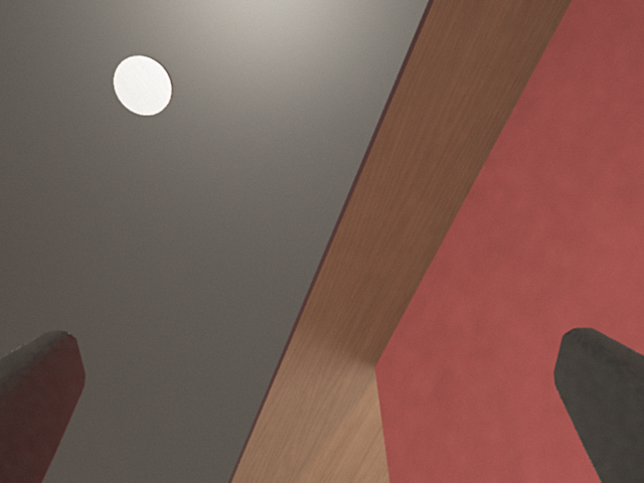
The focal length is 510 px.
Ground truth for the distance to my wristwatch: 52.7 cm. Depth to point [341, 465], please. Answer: about 135.5 cm
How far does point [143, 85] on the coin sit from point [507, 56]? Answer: about 84.8 cm
